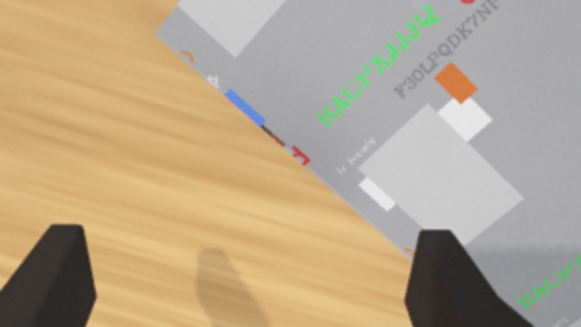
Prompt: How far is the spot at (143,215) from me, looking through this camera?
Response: Roughly 6.3 in from the viewpoint.

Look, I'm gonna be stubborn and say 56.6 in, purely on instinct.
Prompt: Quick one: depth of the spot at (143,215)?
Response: 6.3 in or so.

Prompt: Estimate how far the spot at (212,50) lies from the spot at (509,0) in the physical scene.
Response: Around 2.7 in, point to point.

